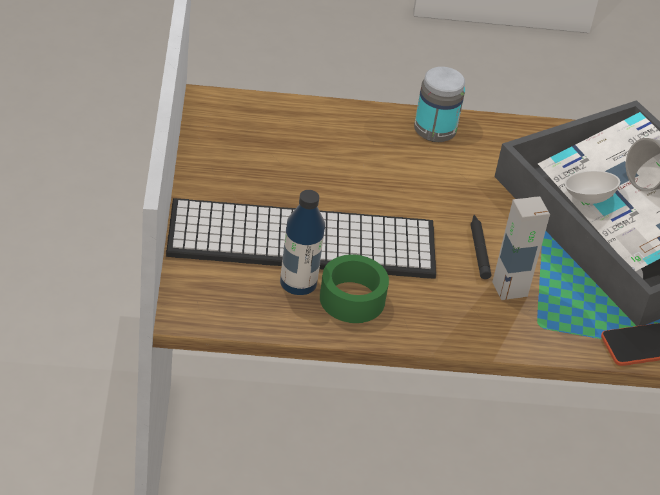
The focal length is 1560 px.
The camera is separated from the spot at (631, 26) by 4.59m.
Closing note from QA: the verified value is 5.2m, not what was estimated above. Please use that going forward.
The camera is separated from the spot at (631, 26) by 5.2m.
